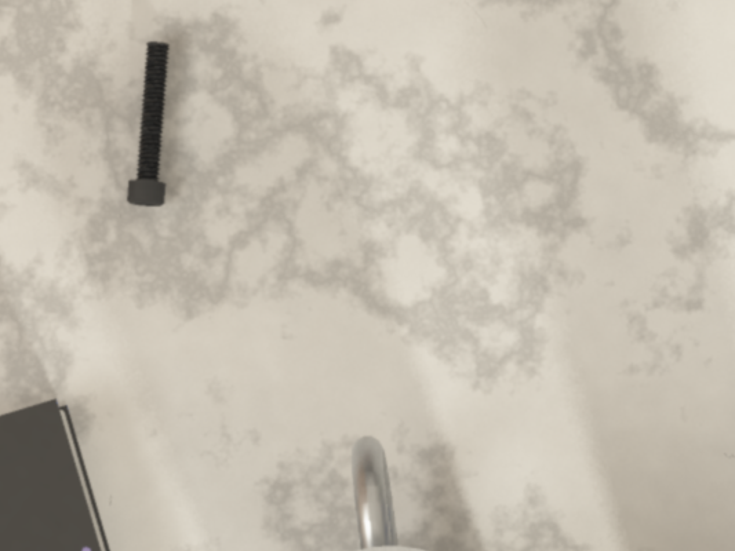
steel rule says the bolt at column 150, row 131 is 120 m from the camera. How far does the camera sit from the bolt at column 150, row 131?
Roughly 125 cm. The 120 m figure must have the wrong number or unit.
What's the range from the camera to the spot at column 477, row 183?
It's about 125 cm away.
